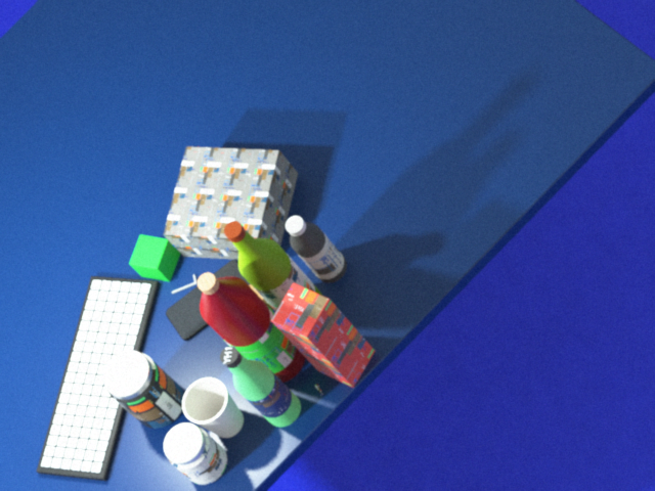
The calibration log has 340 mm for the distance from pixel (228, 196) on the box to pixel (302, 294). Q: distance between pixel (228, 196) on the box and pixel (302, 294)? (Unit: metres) 0.34 meters
